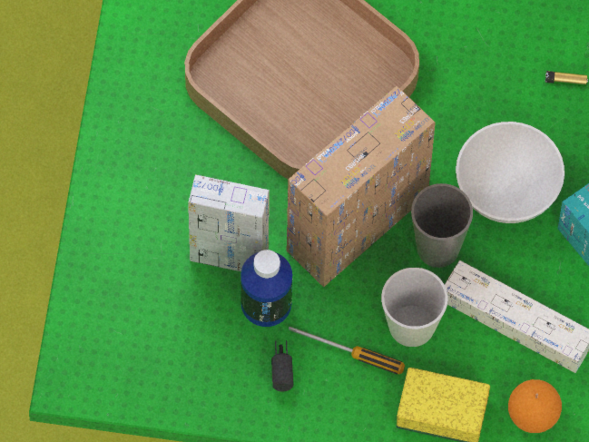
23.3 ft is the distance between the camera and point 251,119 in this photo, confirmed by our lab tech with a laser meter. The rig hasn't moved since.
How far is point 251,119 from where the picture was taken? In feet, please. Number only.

23.3

